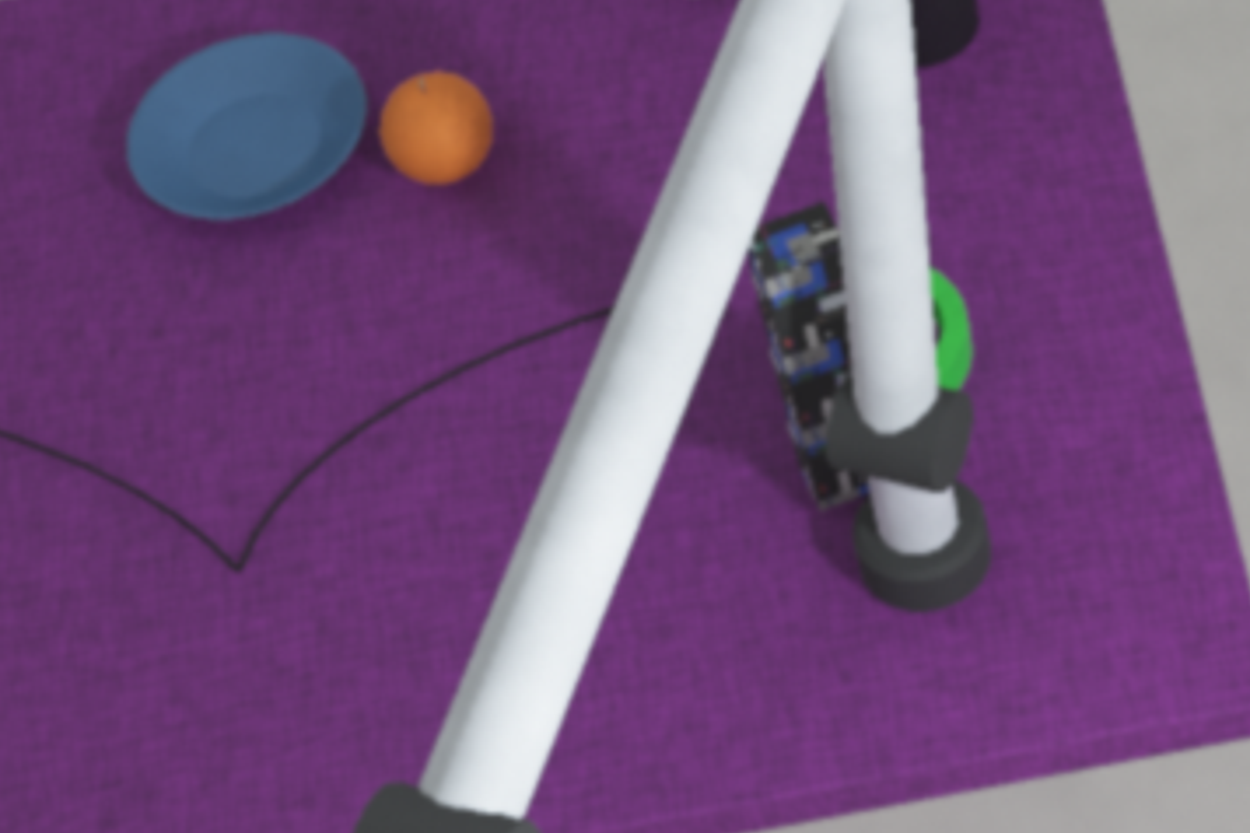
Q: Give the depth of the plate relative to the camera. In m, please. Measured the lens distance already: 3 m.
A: 3 m.
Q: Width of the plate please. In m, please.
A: 0.18 m.
